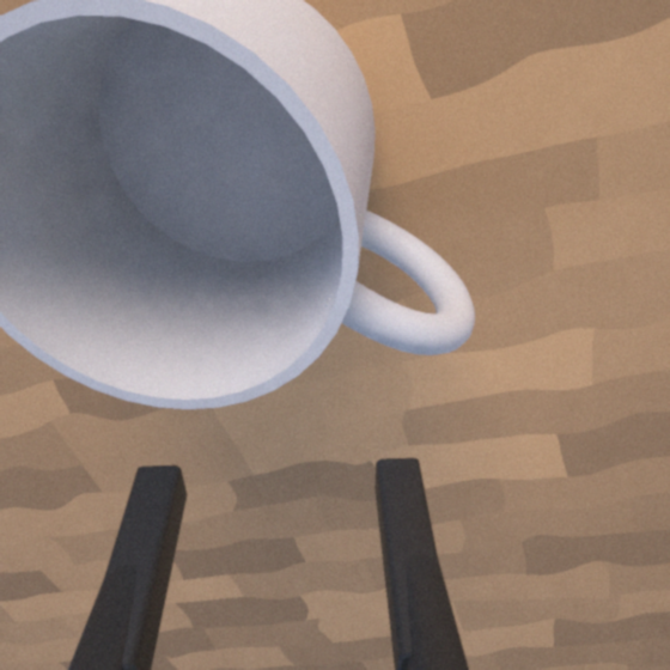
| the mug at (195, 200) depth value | 18.8 cm |
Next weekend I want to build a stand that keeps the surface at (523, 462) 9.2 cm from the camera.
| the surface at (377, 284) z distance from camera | 20.2 cm |
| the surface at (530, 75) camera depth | 16.2 cm |
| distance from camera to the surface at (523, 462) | 24.2 cm |
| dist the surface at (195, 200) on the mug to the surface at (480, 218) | 9 cm |
